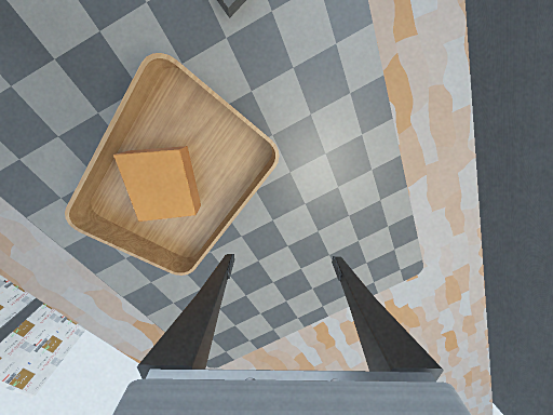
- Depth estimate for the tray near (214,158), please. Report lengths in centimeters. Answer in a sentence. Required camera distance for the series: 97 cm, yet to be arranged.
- The camera sees the tray near (214,158) at a depth of 23.9 cm.
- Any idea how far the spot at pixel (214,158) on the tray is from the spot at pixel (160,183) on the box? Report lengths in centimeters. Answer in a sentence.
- The straight-line distance between the spot at pixel (214,158) on the tray and the spot at pixel (160,183) on the box is 6.4 cm.
